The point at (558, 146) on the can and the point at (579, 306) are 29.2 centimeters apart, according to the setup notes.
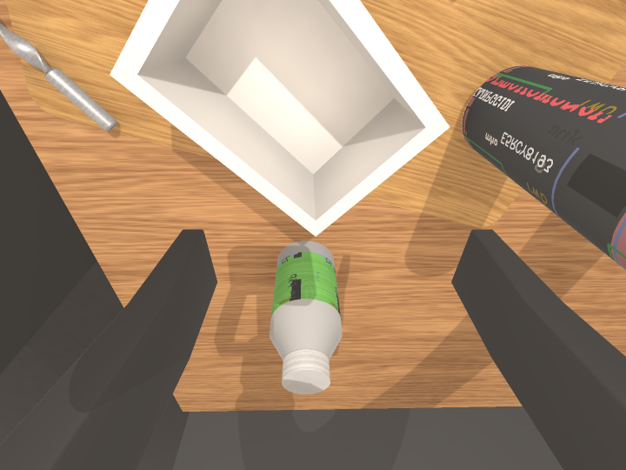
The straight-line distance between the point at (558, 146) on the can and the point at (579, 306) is 29.2 centimeters.
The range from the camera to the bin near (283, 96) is 18.1 centimeters.
